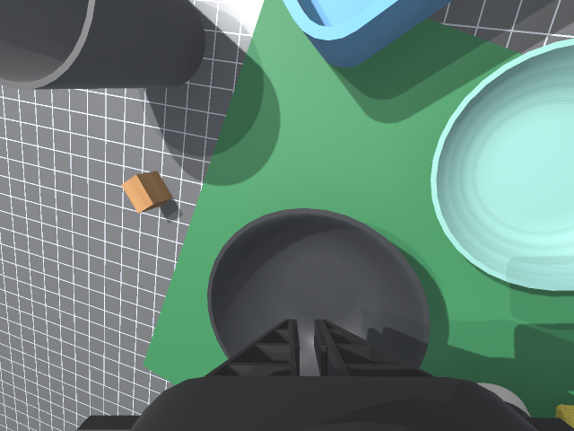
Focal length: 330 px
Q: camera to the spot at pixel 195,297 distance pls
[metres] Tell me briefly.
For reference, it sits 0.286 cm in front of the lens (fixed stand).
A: I think there's been a mix-up: it looks like 0.286 m, not 0.286 cm.
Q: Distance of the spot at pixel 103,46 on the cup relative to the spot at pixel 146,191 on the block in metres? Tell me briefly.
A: Roughly 0.117 m.
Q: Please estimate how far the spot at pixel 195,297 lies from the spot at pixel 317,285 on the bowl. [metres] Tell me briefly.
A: roughly 0.111 m
